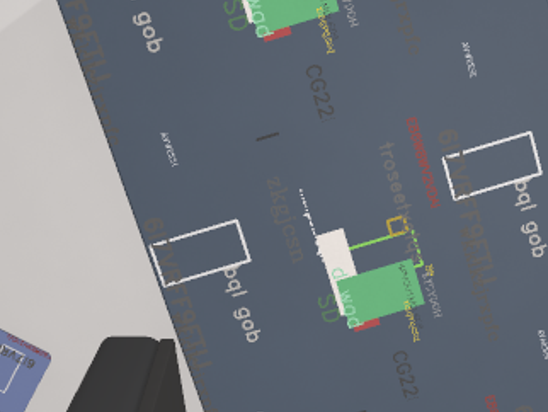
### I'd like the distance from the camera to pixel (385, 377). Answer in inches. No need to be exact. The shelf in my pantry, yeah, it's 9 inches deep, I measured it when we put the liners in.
Pixel (385, 377) sits about 9 inches away.

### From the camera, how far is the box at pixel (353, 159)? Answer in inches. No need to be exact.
Roughly 9 inches.

